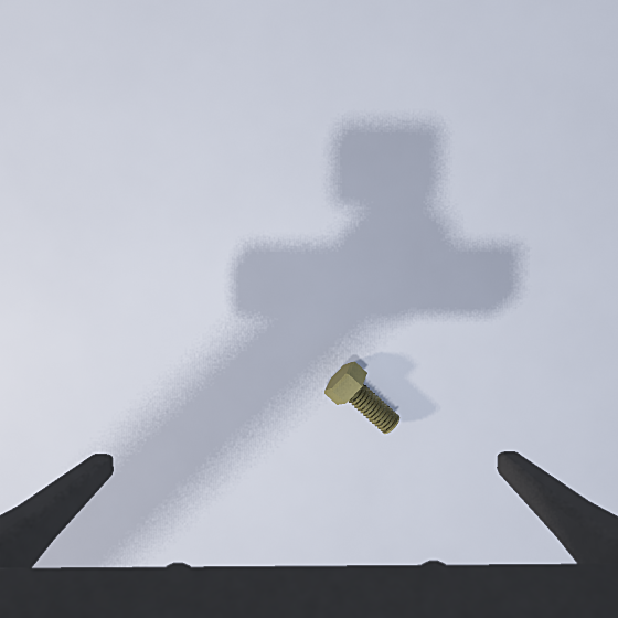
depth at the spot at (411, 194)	0.255 meters.
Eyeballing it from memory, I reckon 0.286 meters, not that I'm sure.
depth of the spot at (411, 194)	0.255 meters.
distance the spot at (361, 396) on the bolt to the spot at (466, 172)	0.157 meters.
